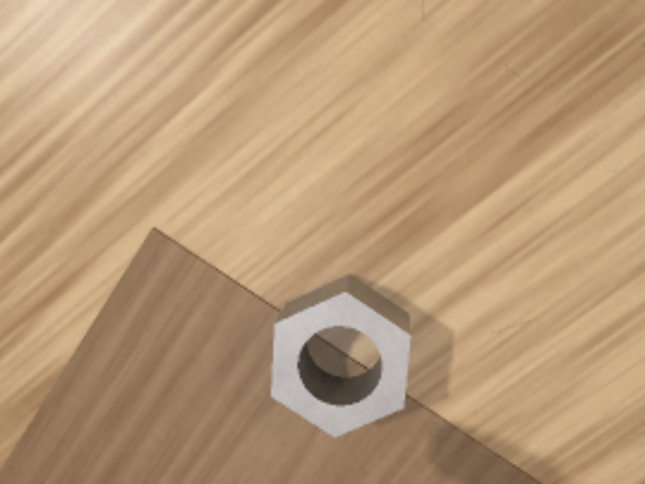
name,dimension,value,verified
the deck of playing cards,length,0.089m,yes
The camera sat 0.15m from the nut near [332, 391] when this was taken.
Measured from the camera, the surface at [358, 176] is 0.15m away.
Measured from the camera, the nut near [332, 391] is 0.15m away.
